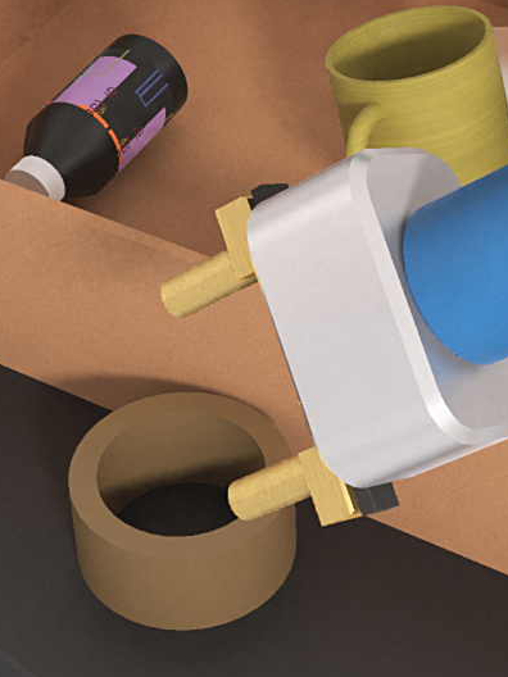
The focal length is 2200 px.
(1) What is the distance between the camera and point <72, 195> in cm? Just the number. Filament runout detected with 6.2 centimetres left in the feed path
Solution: 117.6
